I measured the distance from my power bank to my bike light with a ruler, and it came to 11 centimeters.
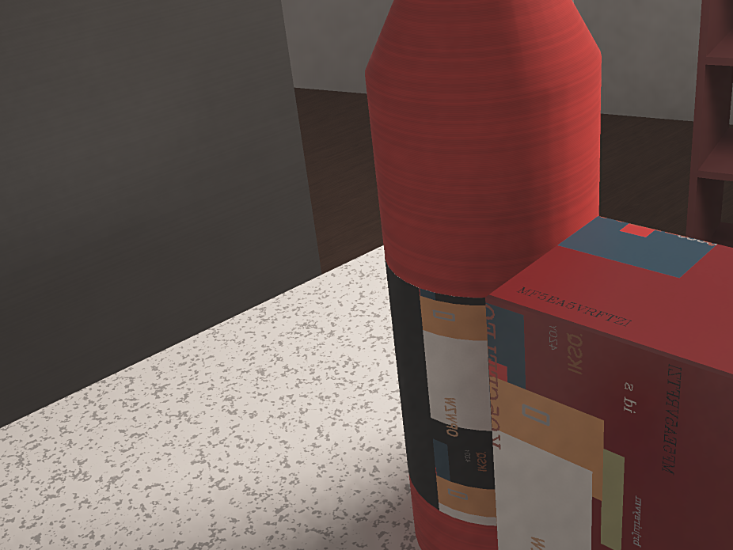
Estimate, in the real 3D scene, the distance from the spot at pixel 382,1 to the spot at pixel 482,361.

around 389 centimeters

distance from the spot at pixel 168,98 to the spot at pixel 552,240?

around 50.3 centimeters

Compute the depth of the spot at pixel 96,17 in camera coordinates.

around 69.4 centimeters

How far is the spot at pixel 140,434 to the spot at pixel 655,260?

around 36.8 centimeters

